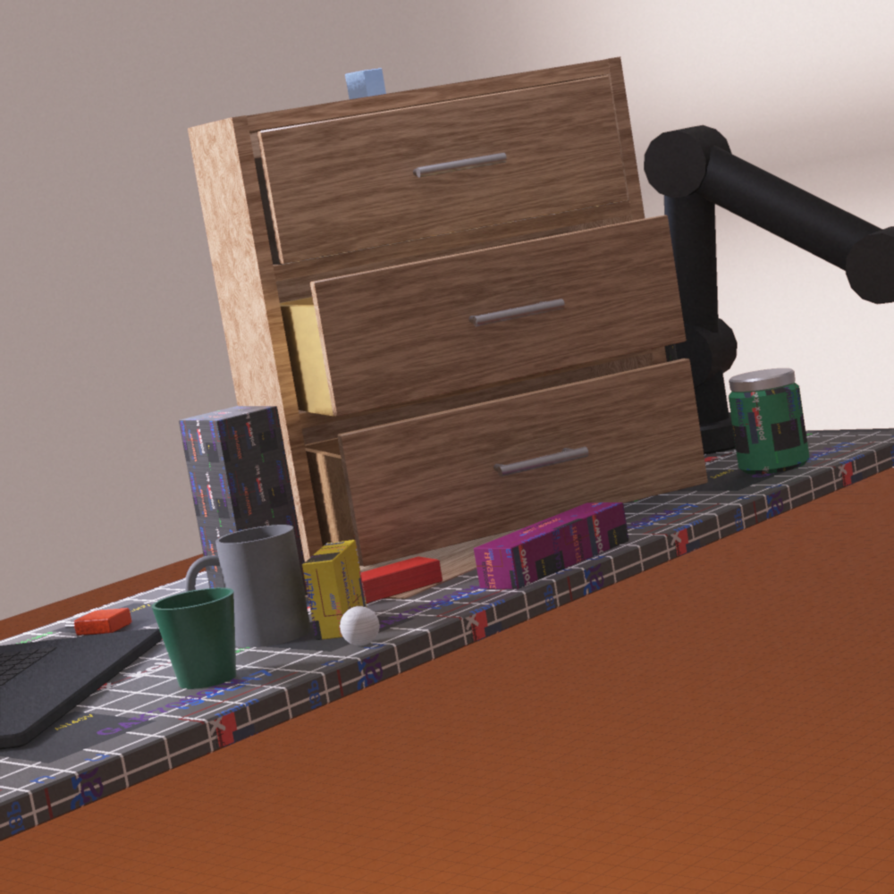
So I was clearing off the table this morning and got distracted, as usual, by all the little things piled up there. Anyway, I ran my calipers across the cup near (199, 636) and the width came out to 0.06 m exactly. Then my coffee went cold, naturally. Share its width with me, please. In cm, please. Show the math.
Real span ~ 6.0 cm (from the question)
No estimate is needed, so the answer is 6.0 cm.
